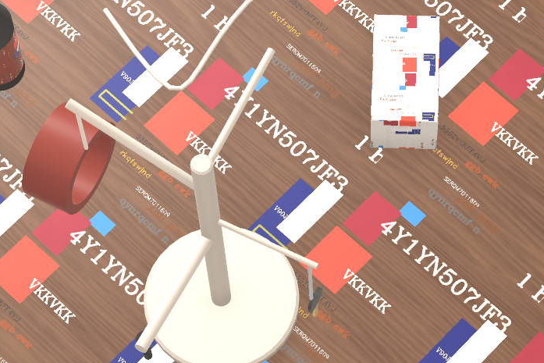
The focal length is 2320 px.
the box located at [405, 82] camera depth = 2.41 m
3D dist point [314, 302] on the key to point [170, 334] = 0.19 m
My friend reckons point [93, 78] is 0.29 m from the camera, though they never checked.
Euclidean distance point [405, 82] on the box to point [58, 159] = 0.41 m
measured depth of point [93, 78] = 2.5 m
